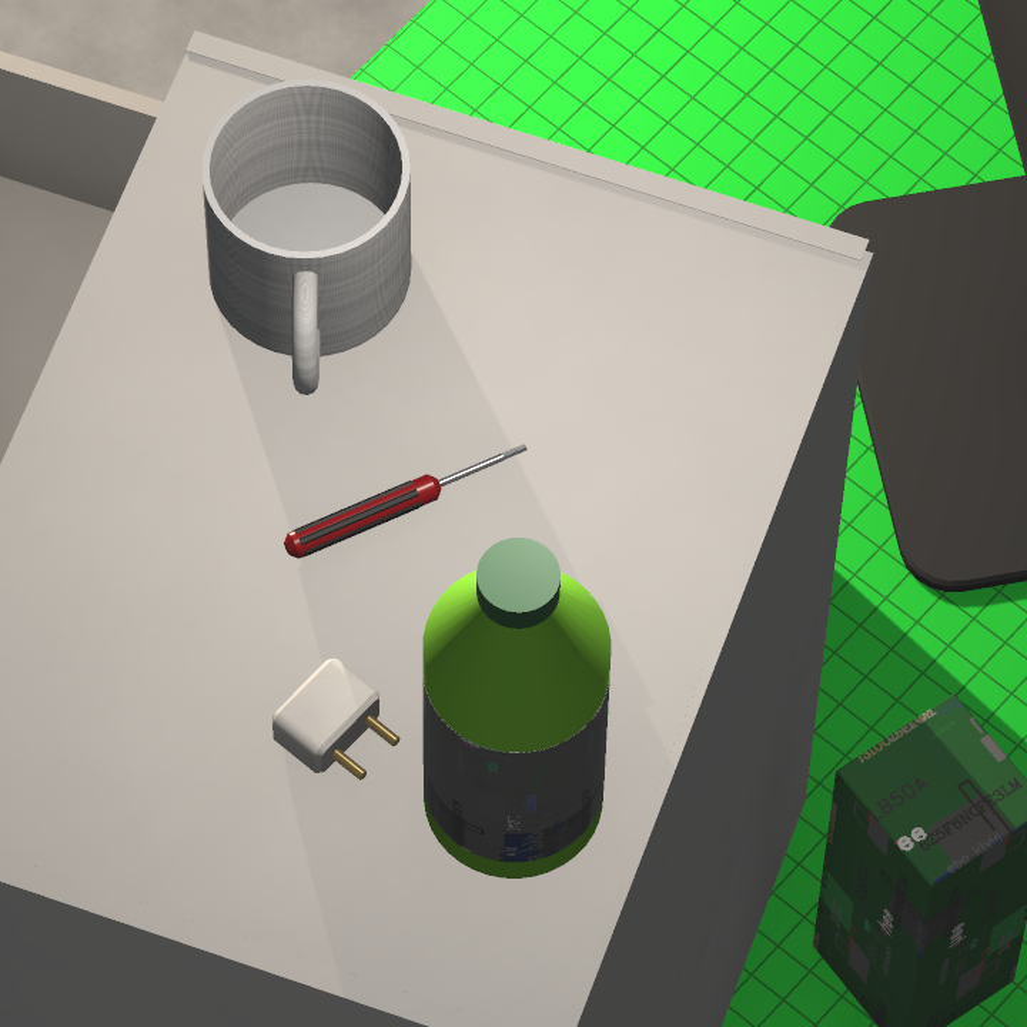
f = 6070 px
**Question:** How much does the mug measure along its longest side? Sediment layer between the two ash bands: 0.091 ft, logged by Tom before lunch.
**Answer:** My estimate is 0.4 ft.

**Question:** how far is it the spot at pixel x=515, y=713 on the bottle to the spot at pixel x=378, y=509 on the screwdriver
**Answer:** Somewhere around 0.7 ft.

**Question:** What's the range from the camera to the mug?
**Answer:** 8 ft from the camera.

